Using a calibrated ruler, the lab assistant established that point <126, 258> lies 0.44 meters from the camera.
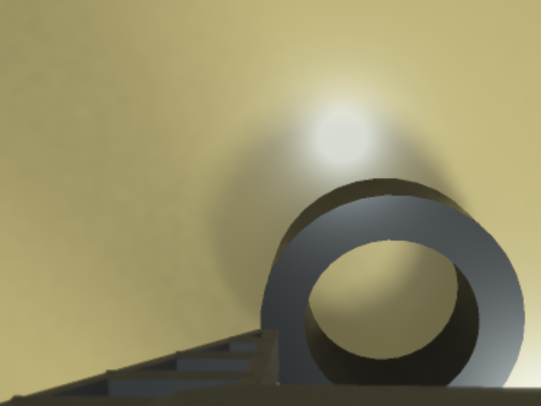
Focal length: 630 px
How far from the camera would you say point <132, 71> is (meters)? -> 0.416
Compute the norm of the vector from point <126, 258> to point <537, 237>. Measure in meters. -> 0.277
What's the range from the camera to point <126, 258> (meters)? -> 0.44
